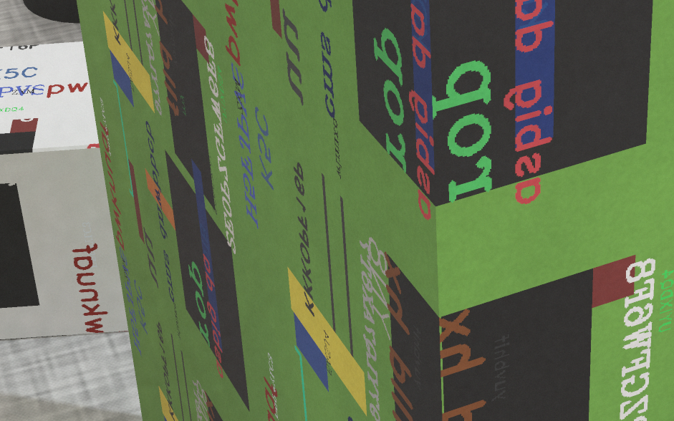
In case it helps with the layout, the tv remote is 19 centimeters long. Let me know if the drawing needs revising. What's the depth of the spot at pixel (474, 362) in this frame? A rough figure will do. 25 centimeters
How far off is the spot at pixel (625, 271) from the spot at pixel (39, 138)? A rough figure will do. 32 centimeters
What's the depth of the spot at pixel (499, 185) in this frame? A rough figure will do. 24 centimeters
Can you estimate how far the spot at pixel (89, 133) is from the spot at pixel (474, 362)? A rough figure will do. 31 centimeters
